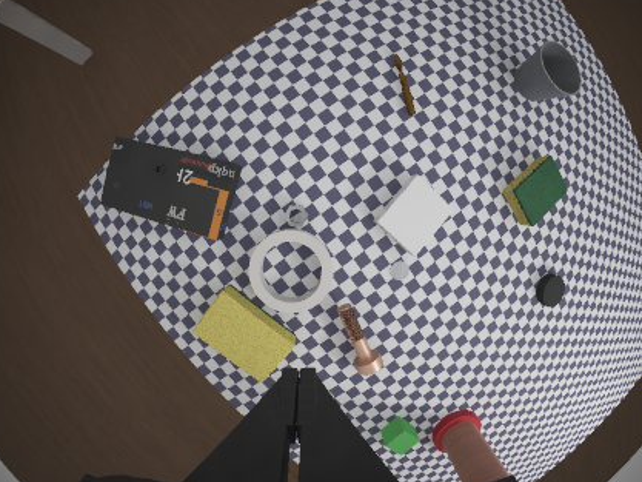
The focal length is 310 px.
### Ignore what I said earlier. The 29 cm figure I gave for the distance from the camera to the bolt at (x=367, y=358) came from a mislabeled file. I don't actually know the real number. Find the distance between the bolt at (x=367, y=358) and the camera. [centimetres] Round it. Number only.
38

